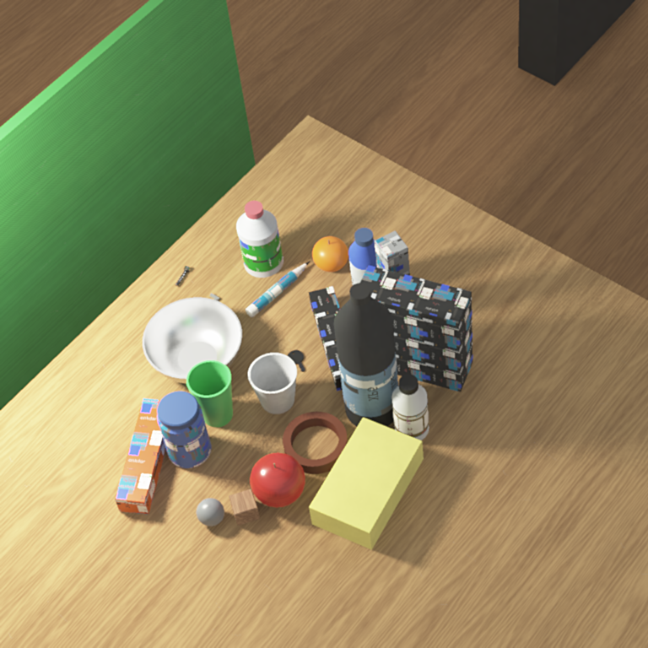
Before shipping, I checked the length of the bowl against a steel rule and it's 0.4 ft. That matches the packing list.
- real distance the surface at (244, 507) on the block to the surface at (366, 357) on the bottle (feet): 0.7
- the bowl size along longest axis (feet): 0.4
